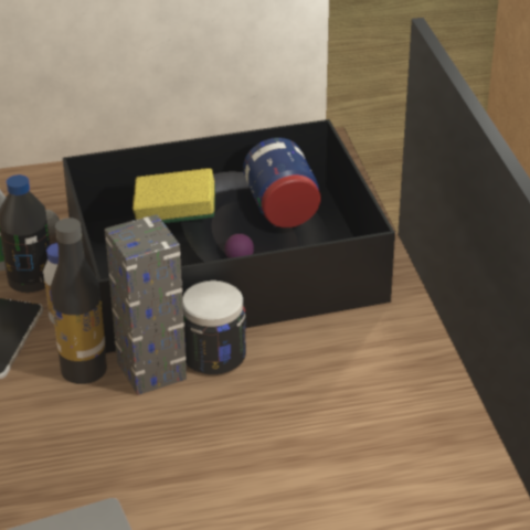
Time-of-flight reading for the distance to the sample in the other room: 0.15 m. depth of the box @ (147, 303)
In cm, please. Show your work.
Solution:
True size ~ 9.0 cm
Edge pixels: (113, 307), (181, 301)
Size in the image = sqrt((181 - 113)**2 + (307 - 301)**2) = 68 px
Focal length ~ 1410 px
Distance = focal length * true size / size in the image = 1410 * 9.0 / 68 = 186.6 cm
